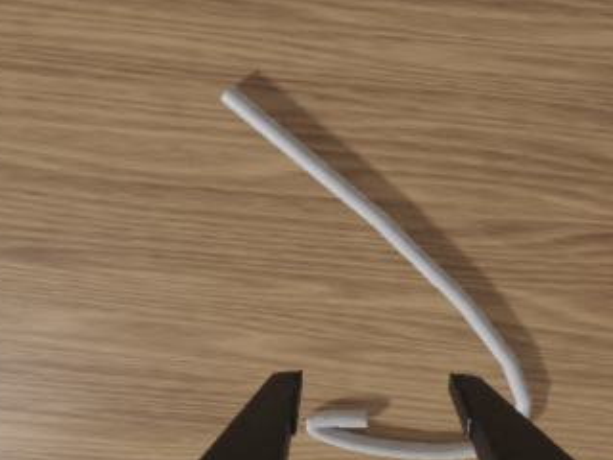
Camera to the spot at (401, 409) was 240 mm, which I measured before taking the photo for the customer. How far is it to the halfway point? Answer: 120 mm
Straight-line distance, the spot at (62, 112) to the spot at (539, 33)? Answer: 206 mm
